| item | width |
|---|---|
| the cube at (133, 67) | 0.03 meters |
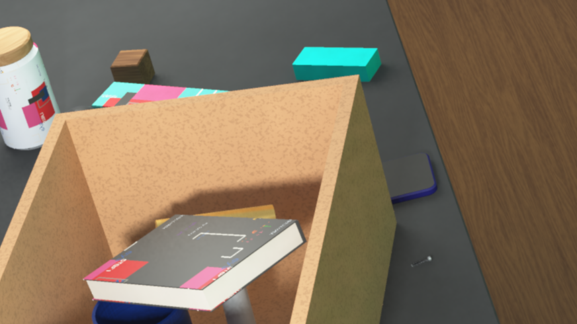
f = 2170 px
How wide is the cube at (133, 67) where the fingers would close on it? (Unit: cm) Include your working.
Physical size ≈ 3.0 cm (your figure)
No estimate is needed, so the answer is 3.0 cm.
